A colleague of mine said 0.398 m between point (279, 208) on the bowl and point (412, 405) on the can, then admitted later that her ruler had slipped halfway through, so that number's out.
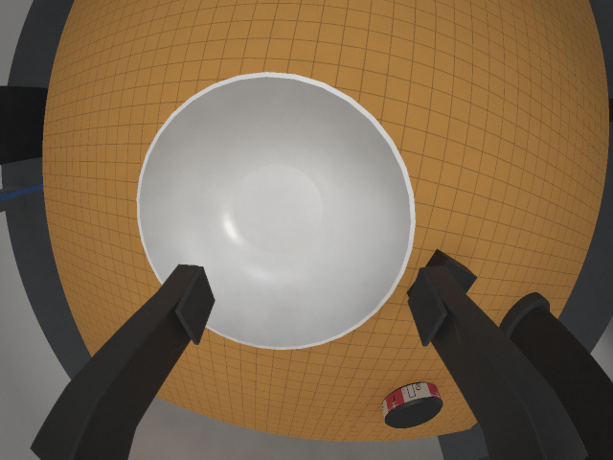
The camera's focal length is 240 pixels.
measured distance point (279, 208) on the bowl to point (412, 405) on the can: 0.287 m.
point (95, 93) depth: 0.174 m.
